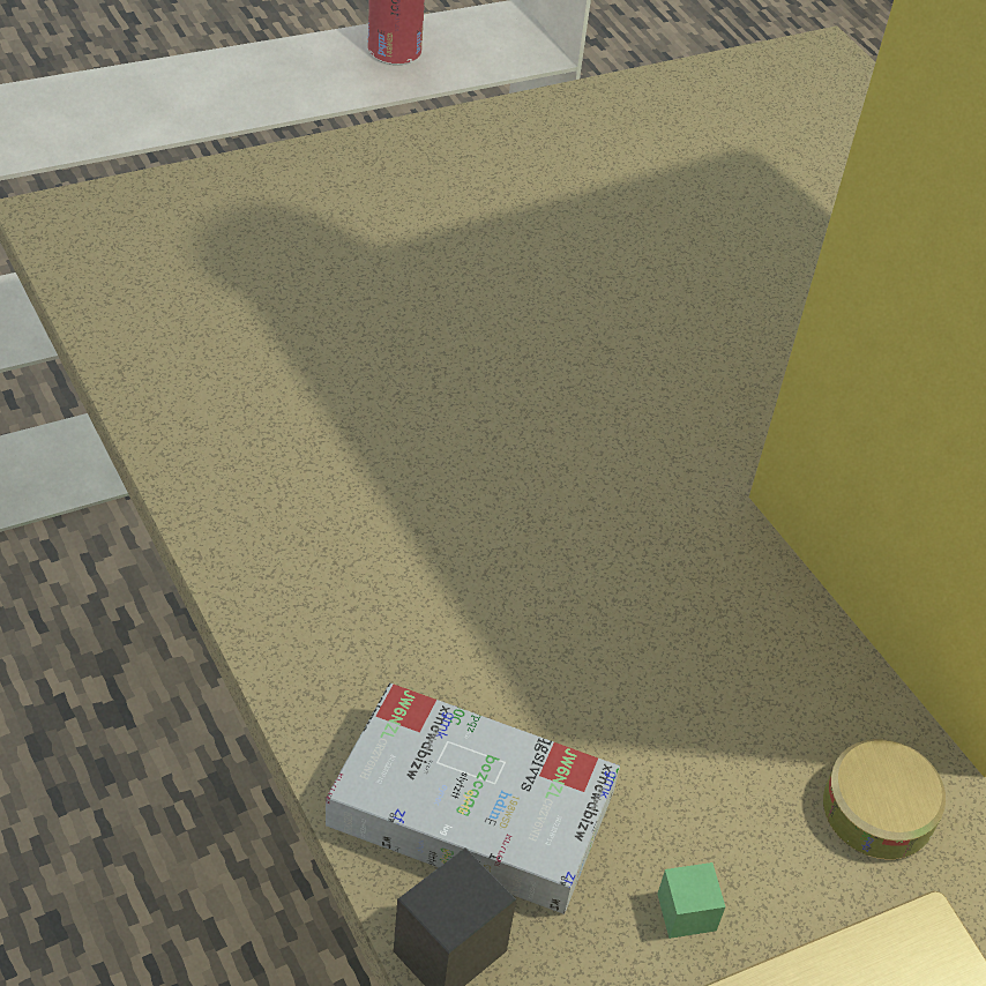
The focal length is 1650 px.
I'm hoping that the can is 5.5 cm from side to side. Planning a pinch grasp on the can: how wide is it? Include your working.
Distance ≈ 118.2 cm
Edges: (831, 773), (936, 825)
Size in pixels = √((936 - 831)² + (825 - 773)²) = 117 px
Actual size = distance · size in pixels / focal length = 118.2 · 117 / 1650 = 8.4 cm
